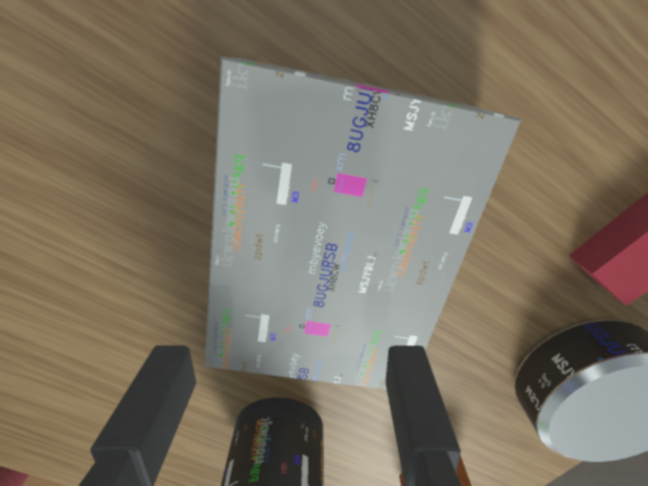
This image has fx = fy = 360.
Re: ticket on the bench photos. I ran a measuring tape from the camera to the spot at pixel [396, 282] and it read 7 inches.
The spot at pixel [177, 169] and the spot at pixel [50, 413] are 9 inches apart.
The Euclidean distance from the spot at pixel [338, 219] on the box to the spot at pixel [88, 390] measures 10 inches.
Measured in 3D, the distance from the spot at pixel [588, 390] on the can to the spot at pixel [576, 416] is 1 inch.
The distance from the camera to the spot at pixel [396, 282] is 7 inches.
